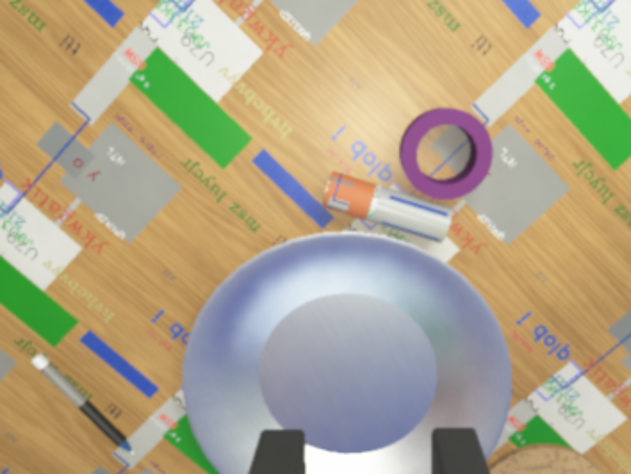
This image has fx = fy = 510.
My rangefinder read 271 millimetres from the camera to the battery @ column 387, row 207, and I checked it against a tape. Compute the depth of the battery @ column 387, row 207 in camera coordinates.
271 millimetres

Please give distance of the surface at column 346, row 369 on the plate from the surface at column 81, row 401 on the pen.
Approx. 167 millimetres

